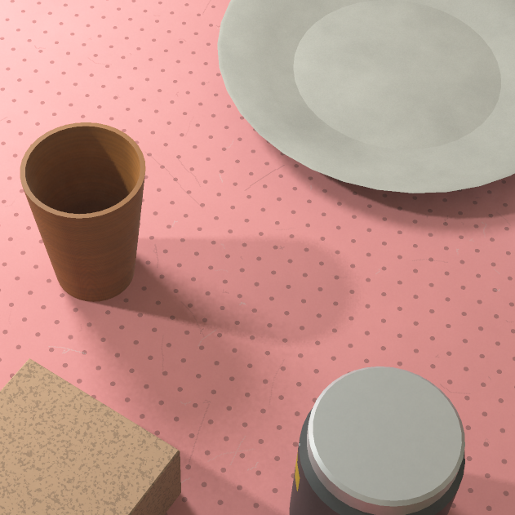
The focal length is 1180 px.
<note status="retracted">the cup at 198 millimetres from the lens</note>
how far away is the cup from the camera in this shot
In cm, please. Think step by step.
Actual size ≈ 11.0 cm
Edges: (65, 125), (126, 287)
Apparent size = √((126 − 65)² + (287 − 125)²) = 173 px
Distance = focal length × actual size / apparent size = 1180 × 11.0 / 173 = 75.0 cm
